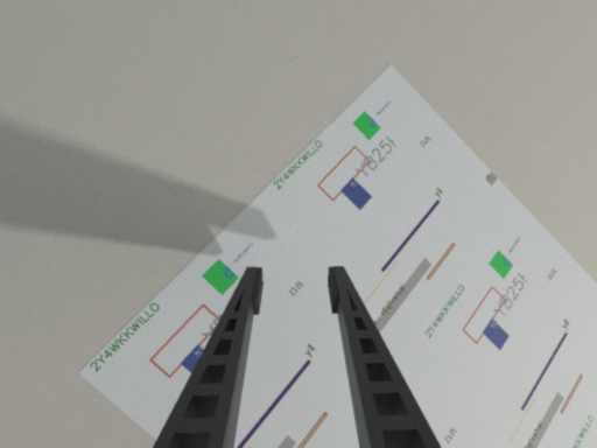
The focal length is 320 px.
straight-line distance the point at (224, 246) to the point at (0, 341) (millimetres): 91
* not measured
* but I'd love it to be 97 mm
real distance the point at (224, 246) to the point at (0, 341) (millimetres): 91
